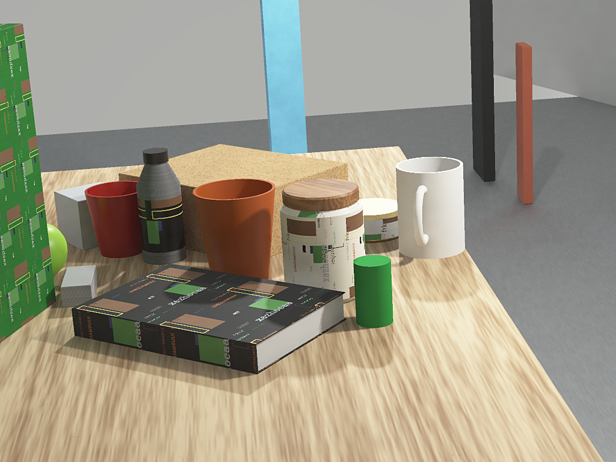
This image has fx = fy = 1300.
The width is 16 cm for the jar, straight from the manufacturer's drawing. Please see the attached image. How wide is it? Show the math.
Real size ≈ 16.0 cm, as given
So the width is 16.0 cm.
